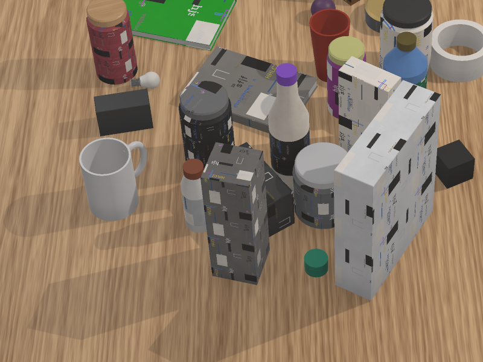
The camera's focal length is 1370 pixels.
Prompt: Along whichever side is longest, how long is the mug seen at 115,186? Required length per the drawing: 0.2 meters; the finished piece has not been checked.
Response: 0.12 meters

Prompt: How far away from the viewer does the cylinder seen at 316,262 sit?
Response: 1.97 meters

